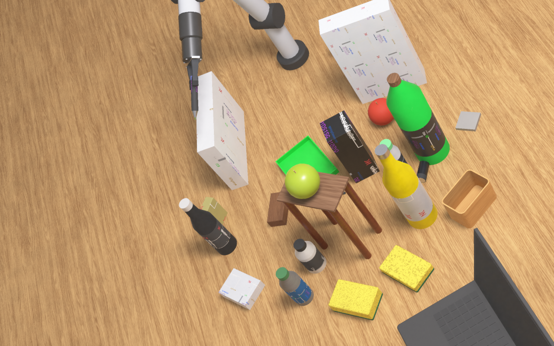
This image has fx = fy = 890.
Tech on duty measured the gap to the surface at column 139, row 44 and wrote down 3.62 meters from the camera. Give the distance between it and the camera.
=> According to the information above, 3.62 meters.
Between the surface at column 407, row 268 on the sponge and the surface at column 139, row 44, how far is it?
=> Straight line: 1.66 meters.
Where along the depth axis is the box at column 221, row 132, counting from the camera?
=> That's 2.88 meters.
